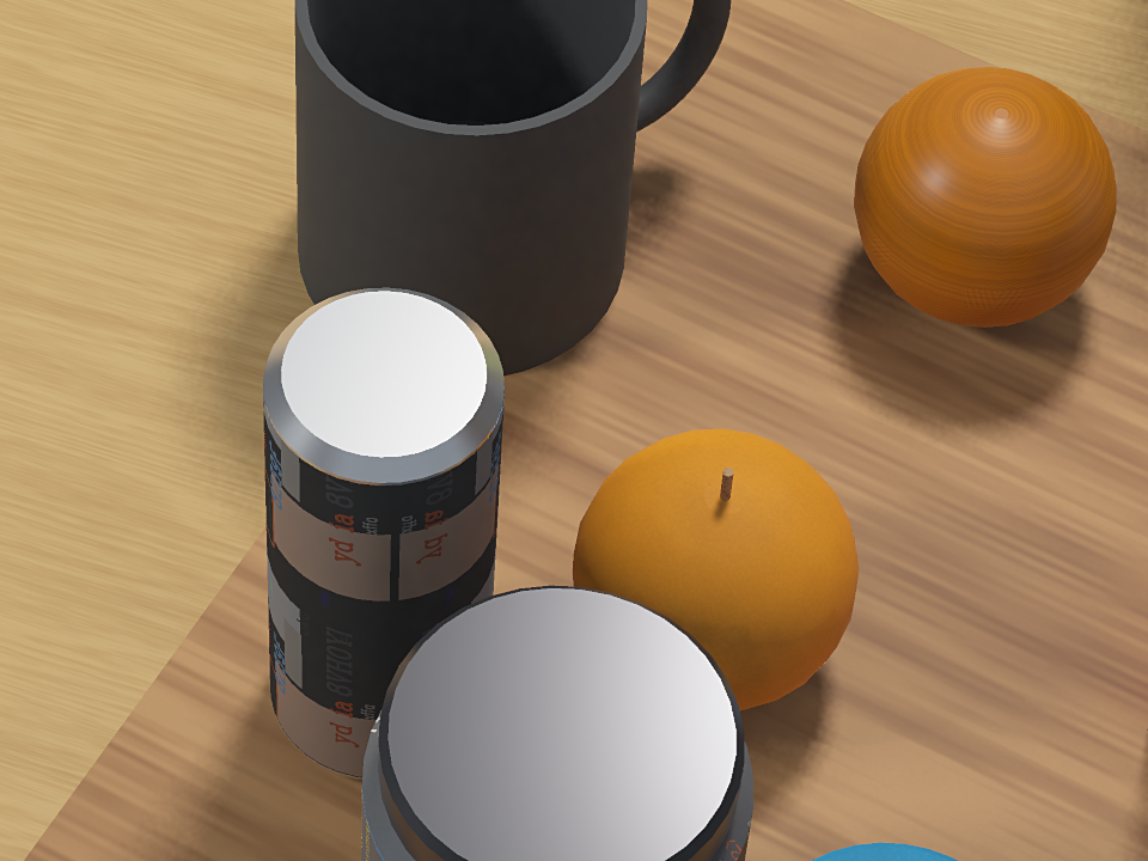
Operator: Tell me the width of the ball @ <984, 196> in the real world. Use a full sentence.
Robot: In reality, the ball @ <984, 196> is 0.066 m wide.
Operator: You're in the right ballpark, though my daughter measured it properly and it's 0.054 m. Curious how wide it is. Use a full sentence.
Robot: The physical width of the ball @ <984, 196> comes out to 0.054 m.
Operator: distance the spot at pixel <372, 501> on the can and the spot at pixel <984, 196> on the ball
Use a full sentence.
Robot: The vector from the spot at pixel <372, 501> on the can to the spot at pixel <984, 196> on the ball has a length of 0.176 m.
